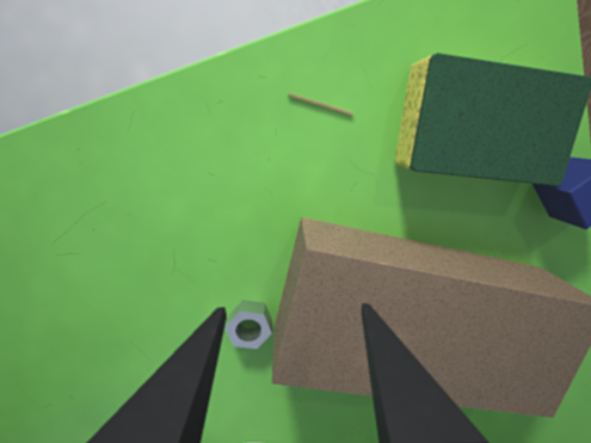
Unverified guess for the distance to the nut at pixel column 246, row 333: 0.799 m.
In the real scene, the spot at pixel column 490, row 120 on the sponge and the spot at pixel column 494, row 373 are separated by 0.176 m, point to point.
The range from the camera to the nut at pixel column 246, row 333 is 0.266 m.
